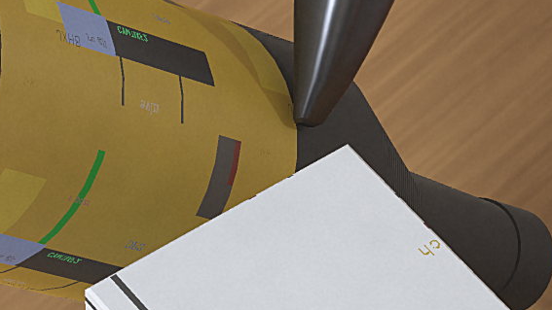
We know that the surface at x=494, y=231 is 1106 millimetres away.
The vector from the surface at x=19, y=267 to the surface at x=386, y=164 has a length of 121 millimetres.
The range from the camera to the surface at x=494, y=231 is 1106 millimetres.
